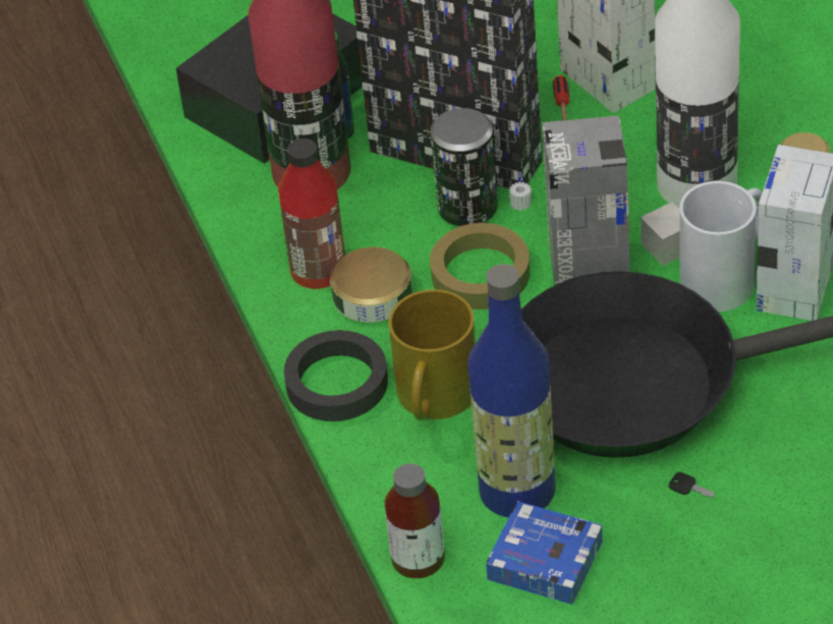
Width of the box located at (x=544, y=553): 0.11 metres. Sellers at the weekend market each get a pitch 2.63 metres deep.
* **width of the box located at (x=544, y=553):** 0.11 metres.
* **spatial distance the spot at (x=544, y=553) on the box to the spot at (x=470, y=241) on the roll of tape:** 0.52 metres.
